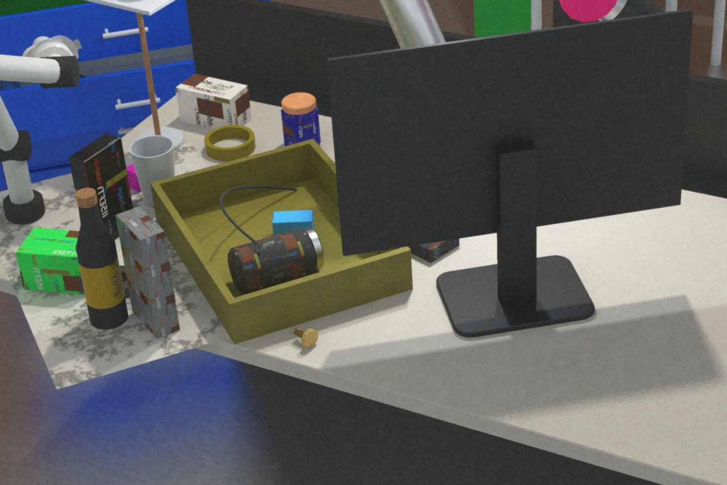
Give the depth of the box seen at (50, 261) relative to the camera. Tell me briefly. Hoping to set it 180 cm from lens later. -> Around 240 cm.
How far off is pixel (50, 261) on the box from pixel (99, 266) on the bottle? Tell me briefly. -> ~16 cm
